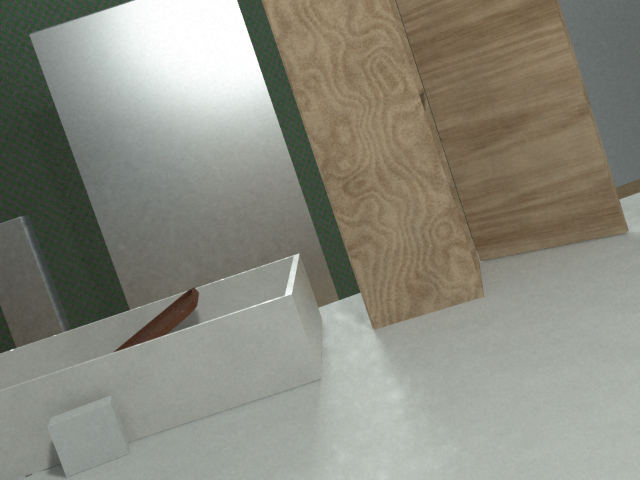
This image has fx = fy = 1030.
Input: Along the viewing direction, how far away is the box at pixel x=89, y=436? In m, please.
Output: 1.31
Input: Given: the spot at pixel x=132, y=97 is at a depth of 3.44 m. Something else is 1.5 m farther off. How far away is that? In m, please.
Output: 4.94
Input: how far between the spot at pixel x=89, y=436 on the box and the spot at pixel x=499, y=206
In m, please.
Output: 0.8
